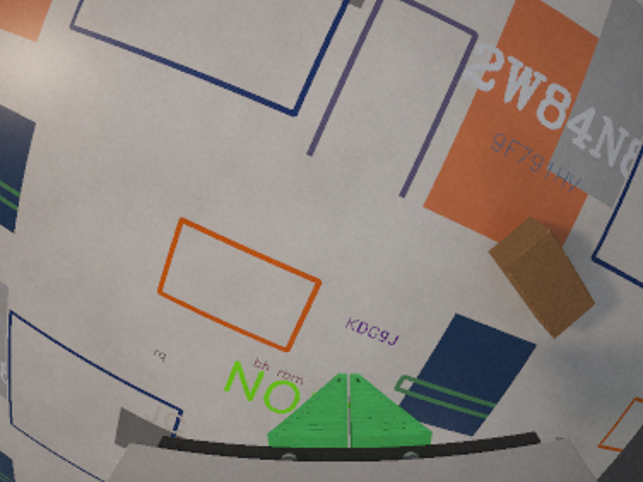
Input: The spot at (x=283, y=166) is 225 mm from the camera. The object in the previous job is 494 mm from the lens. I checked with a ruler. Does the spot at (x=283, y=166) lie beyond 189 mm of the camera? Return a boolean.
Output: true
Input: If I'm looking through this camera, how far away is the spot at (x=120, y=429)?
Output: 291 mm
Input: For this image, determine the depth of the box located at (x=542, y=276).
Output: 202 mm
